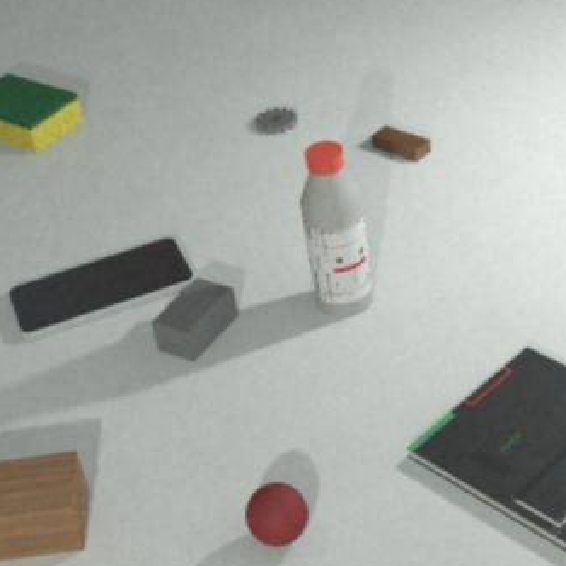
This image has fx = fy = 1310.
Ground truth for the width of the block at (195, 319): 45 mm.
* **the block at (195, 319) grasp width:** 45 mm
